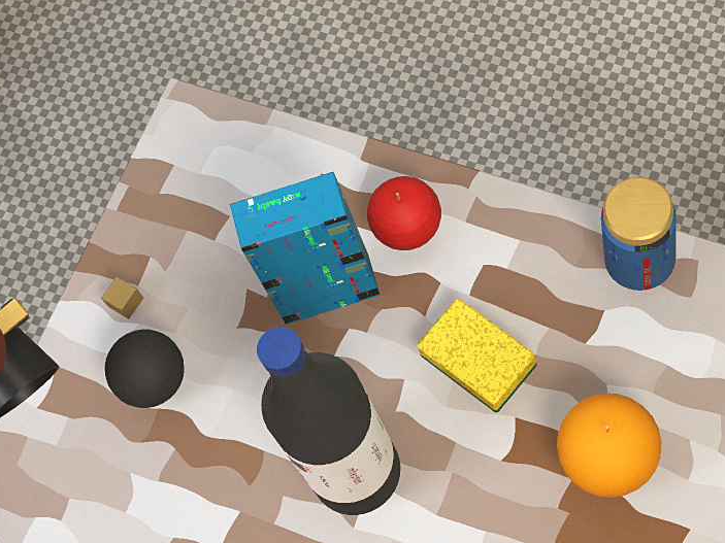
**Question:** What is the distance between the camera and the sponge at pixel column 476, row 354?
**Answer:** The camera is 1.38 m from the sponge at pixel column 476, row 354.

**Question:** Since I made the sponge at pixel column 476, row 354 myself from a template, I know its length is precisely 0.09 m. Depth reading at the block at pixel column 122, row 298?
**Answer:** The depth is 1.48 m.

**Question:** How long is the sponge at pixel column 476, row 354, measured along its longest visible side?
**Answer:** You said it's 0.09 m.

